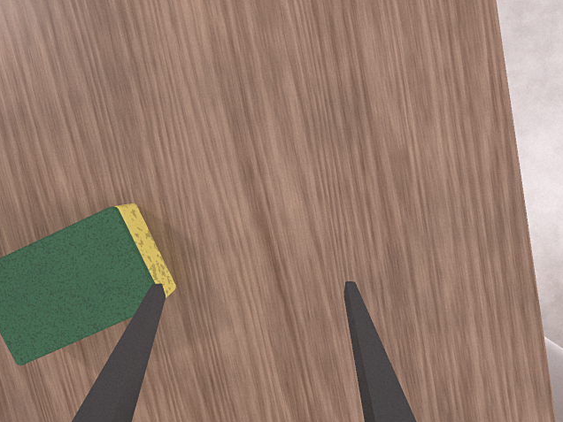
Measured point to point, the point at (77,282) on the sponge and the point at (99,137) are 8.9 centimeters apart.
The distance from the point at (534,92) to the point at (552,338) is 64.5 centimeters.
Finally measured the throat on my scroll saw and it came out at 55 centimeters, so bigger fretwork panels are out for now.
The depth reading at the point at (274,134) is 22.4 centimeters.
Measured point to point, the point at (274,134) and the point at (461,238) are 13.1 centimeters apart.
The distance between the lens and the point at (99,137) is 22.8 centimeters.
